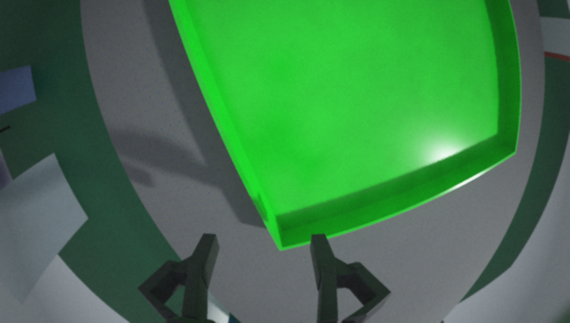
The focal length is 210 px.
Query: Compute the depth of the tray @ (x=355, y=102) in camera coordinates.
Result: 0.127 m
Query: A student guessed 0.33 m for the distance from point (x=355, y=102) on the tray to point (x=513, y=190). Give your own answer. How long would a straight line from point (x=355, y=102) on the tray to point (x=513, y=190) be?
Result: 0.317 m
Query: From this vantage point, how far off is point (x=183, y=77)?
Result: 0.12 m
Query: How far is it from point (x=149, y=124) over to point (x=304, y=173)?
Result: 0.124 m
